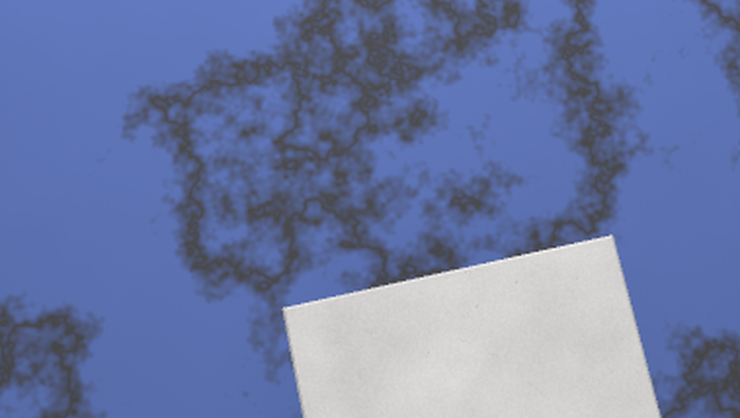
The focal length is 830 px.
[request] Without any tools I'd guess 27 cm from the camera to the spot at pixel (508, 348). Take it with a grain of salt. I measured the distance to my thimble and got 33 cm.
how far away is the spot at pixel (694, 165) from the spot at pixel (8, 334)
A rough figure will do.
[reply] ~28 cm
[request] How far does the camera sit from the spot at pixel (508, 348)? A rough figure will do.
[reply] Looks like 24 cm.
